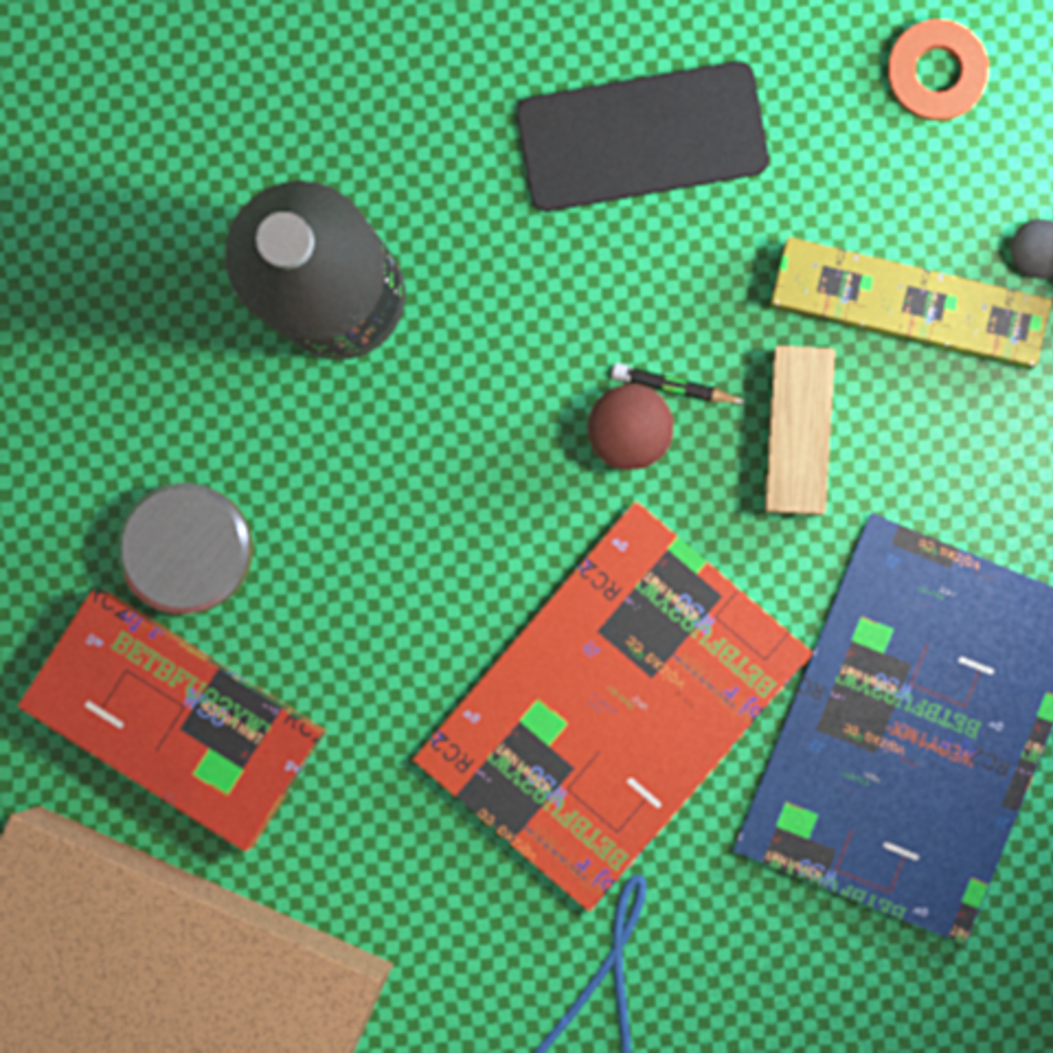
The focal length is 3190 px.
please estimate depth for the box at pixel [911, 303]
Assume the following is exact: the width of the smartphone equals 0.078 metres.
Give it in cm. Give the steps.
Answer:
Real size ≈ 4.6 cm
Edge pixels: (903, 337), (919, 269)
Size in the image = √((919 − 903)² + (337 − 269)²) = 70 px
Distance = focal length × real size / size in the image = 3190 × 4.6 / 70 = 209.6 cm
